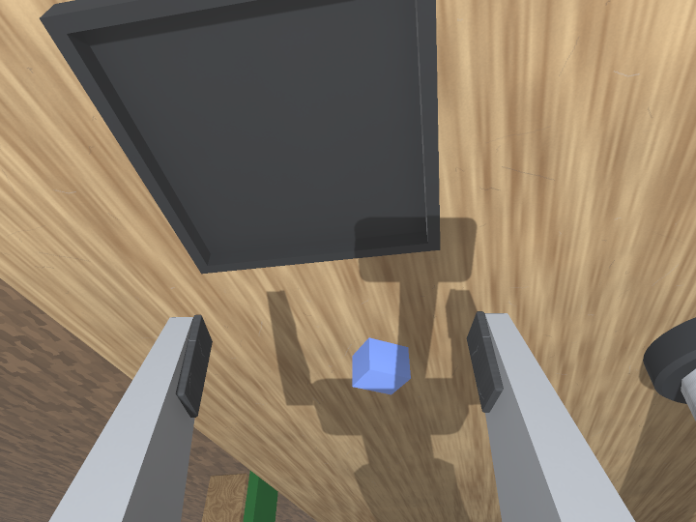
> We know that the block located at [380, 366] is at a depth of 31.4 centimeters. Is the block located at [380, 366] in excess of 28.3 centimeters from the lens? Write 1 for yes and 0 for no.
1
